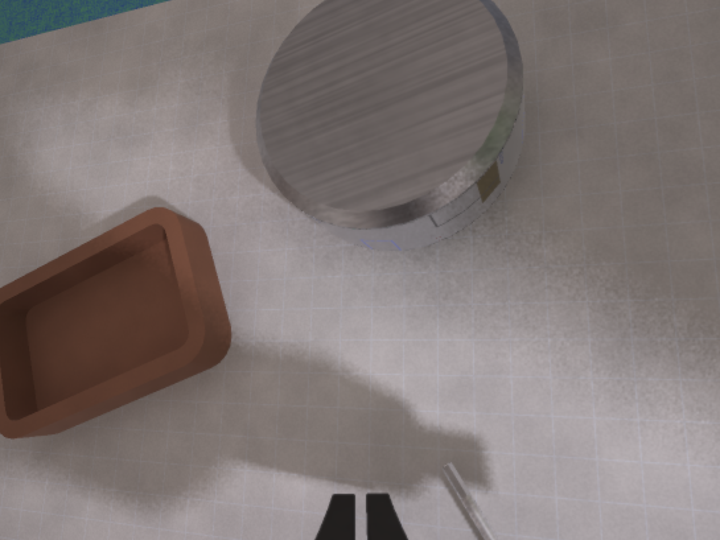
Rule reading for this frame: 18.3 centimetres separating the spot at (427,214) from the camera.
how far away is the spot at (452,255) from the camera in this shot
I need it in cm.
The camera is separated from the spot at (452,255) by 21.7cm.
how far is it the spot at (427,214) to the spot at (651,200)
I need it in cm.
The 3D distance between the spot at (427,214) and the spot at (651,200) comes to 9.1cm.
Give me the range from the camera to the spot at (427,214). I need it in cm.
The range from the camera to the spot at (427,214) is 18.3cm.
